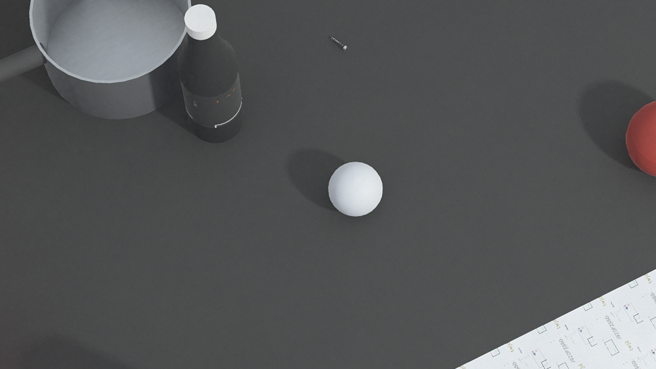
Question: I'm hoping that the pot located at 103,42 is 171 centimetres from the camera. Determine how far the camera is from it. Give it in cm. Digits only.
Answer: 214

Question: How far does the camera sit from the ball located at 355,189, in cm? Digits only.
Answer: 201

